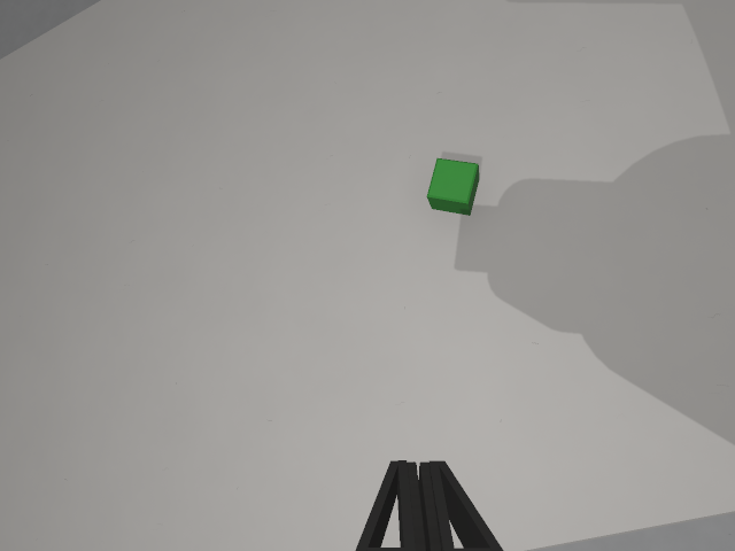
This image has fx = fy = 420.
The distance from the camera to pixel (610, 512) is 30.2 centimeters.
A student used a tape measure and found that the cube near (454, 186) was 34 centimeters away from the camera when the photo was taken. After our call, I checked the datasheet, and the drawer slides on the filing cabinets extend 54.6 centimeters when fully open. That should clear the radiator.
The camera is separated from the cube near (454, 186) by 34 centimeters.
